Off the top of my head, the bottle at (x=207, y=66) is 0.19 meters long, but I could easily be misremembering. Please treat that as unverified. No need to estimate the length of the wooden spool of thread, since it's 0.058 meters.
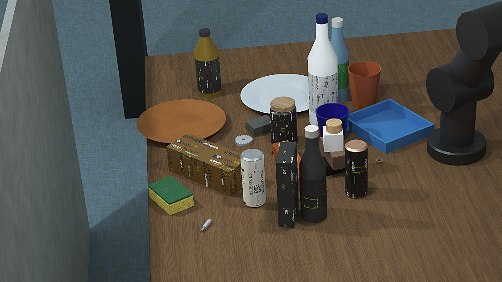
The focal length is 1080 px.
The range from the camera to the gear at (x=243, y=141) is 2.77 meters.
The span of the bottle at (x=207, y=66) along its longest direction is 0.2 meters.
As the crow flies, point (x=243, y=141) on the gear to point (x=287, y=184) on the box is 0.42 meters.
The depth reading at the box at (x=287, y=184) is 2.38 meters.
